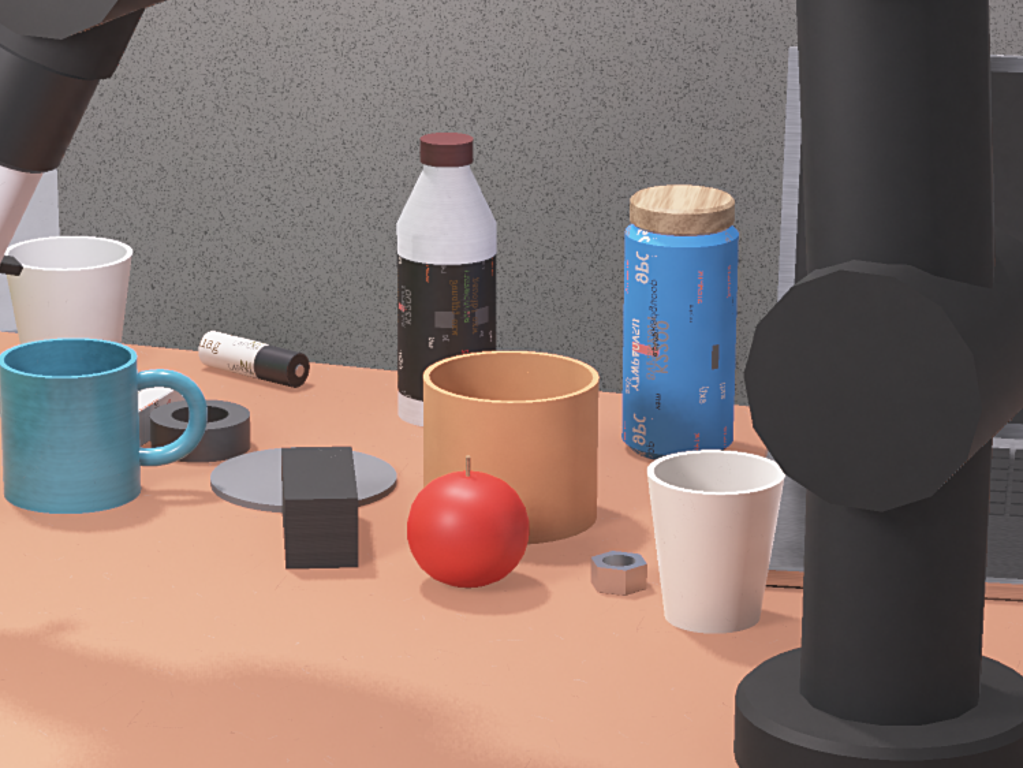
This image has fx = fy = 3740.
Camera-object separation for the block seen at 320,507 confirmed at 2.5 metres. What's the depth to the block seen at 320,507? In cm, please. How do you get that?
Distance ≈ 250.0 cm (your figure)
No estimate is needed, so the answer is 250.0 cm.
